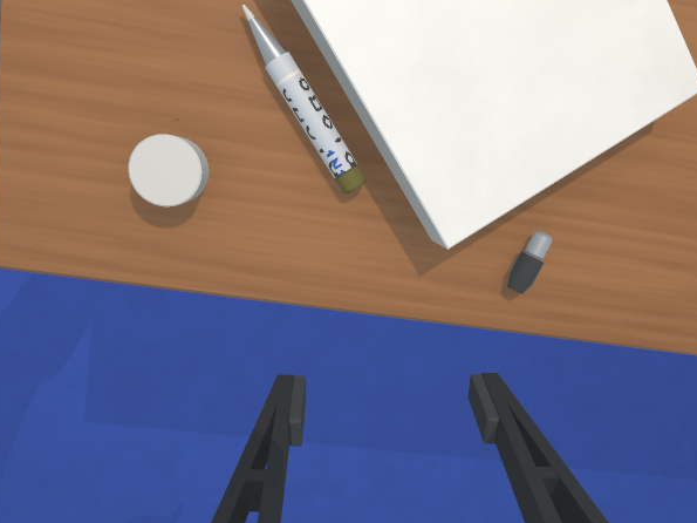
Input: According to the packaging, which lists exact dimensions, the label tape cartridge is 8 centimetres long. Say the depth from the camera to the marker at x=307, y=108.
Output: around 26.2 centimetres
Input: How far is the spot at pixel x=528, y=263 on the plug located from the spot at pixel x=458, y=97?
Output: around 9.7 centimetres
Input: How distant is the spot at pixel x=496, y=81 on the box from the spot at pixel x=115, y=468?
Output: around 108.5 centimetres
